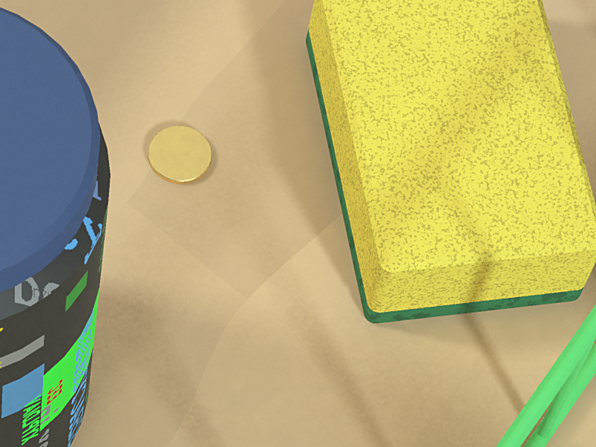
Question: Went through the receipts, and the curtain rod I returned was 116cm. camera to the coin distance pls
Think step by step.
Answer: True size ~ 1.8 cm
Edge pixels: (149, 149), (211, 160)
Size in pixels = sqrt((211 - 149)**2 + (160 - 149)**2) = 63 px
Focal length ~ 2660 px
Depth = focal length * true size / size in pixels = 2660 * 1.8 / 63 = 76.0 cm
